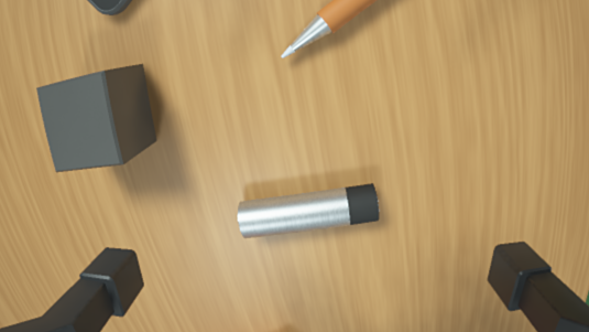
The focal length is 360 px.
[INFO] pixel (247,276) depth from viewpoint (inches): 7.8
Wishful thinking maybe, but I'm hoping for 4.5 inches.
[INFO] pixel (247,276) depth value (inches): 7.8
